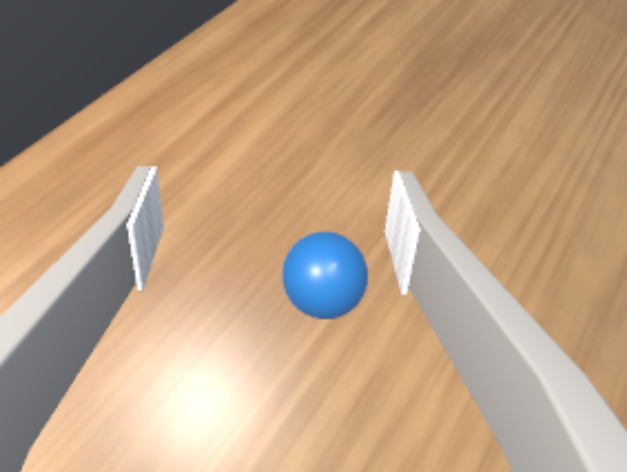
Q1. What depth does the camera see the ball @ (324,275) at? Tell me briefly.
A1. I'd say 223 mm.

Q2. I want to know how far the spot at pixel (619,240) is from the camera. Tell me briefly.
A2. Roughly 322 mm.

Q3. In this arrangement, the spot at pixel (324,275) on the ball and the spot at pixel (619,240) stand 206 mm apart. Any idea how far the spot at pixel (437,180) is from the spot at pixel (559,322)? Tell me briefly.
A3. 99 mm

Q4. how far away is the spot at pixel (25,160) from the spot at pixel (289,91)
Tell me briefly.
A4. Straight line: 148 mm.

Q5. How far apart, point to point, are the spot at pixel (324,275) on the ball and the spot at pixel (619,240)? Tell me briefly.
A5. Using the given value, 206 mm.

